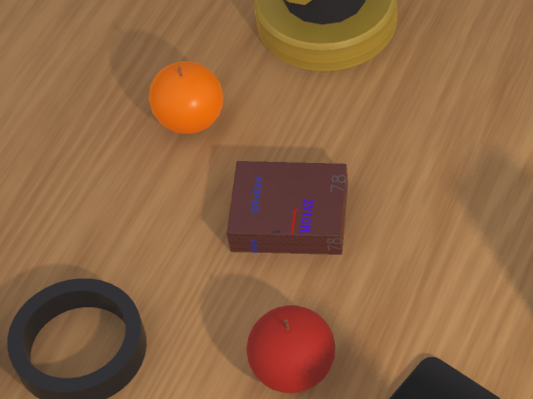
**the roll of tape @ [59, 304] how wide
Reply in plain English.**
The roll of tape @ [59, 304]: about 9.7 cm.

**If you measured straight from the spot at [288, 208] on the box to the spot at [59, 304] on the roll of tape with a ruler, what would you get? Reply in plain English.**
Around 19.1 cm.

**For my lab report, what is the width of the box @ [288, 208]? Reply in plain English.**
Looks like 9.1 cm.

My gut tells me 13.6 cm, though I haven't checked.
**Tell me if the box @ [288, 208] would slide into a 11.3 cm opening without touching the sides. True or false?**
true

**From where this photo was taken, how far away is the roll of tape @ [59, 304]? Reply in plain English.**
I'd estimate 102.3 cm.

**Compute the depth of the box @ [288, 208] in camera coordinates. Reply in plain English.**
That's 105.8 cm.

